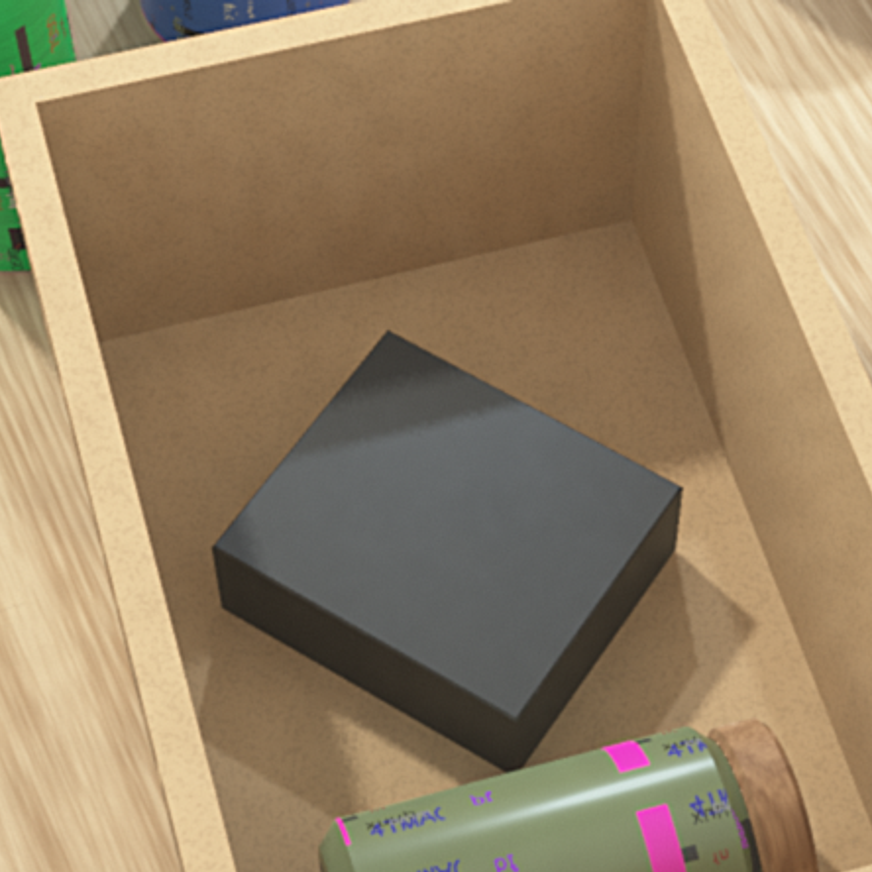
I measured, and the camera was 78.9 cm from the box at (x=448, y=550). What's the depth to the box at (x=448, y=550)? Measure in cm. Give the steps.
Depth = 78.9 cm (given)
There's nothing to calculate: the depth is 78.9 cm.
